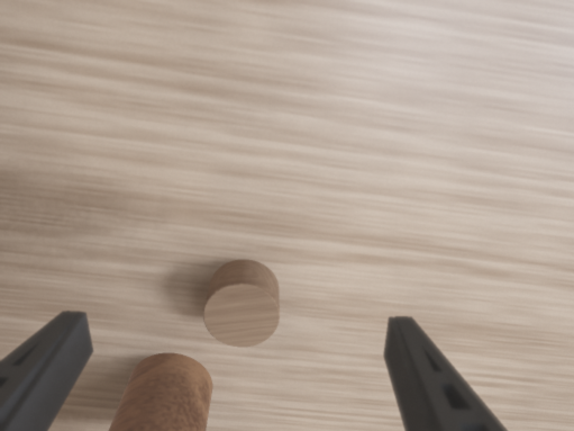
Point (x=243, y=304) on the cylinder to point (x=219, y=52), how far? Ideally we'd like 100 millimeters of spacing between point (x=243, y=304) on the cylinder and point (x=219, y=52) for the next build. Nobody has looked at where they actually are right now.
Approx. 95 millimeters
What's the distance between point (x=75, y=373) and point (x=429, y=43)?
Approx. 151 millimeters
